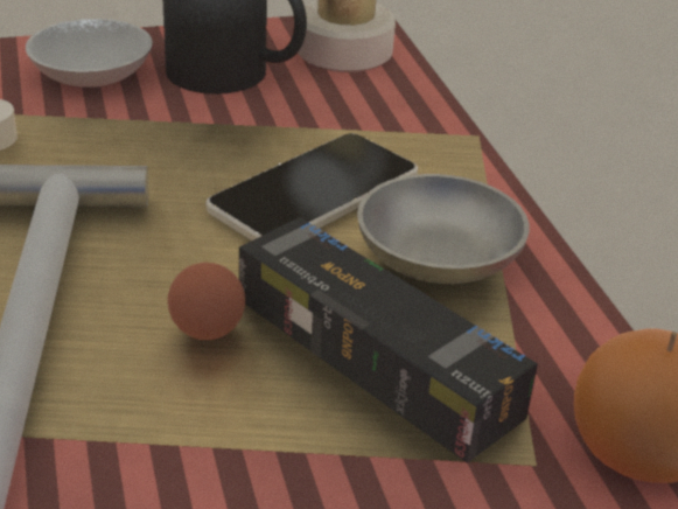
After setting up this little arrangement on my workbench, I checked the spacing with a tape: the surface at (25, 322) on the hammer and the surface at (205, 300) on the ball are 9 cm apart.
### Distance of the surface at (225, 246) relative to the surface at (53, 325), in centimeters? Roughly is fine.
12 cm.

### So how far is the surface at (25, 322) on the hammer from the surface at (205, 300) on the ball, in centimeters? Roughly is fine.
9 cm.

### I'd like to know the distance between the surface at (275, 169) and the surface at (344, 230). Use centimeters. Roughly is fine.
7 cm.

